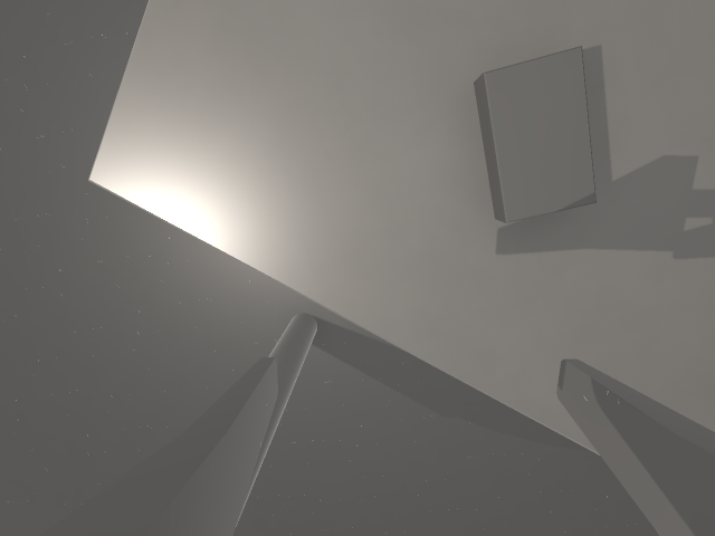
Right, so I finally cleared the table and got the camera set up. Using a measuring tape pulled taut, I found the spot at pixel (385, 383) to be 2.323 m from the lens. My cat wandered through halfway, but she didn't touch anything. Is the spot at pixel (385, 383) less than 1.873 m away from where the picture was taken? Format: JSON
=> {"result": false}
